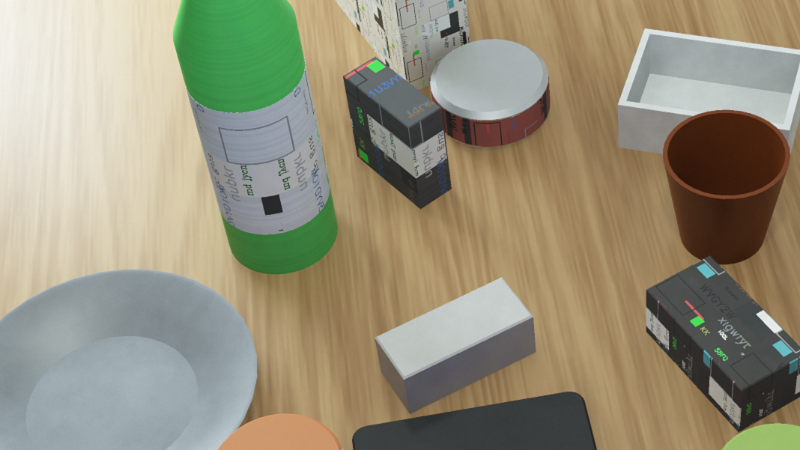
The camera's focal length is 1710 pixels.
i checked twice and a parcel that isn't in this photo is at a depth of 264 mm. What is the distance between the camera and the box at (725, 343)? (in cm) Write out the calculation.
Physical size ≈ 10.7 cm
Edge pixels: (667, 278), (784, 405)
Size in pixels = √((784 − 667)² + (405 − 278)²) = 173 px
Depth = focal length × physical size ÷ size in pixels = 1710 × 10.7 ÷ 173 = 105.8 cm
